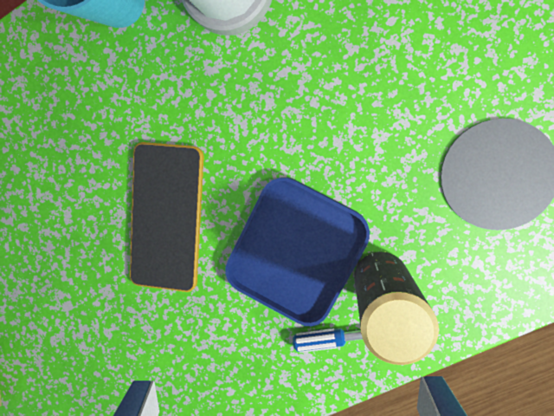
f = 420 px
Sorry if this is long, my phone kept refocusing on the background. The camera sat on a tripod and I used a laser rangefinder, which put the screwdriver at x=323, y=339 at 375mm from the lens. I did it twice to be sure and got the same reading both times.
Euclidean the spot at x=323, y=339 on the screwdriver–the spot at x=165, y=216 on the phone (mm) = 184
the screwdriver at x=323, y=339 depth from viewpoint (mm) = 375
